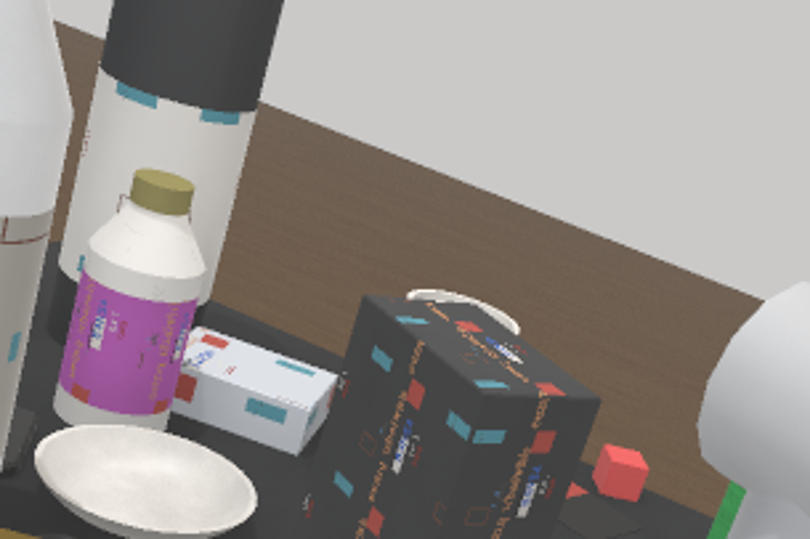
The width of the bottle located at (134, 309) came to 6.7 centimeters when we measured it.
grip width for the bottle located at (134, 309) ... 6.7 centimeters
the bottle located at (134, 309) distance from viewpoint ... 85.8 centimeters
